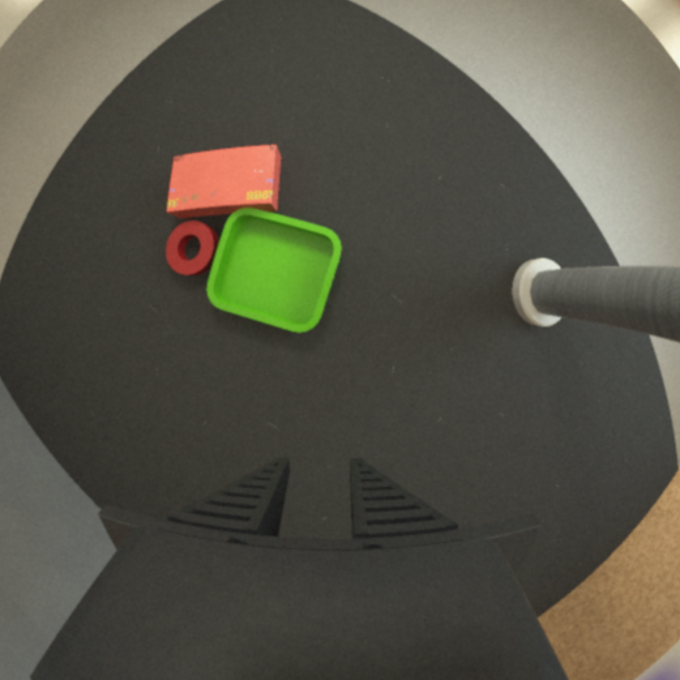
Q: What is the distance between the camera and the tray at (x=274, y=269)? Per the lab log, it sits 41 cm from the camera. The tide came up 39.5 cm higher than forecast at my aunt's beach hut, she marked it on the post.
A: 41 cm
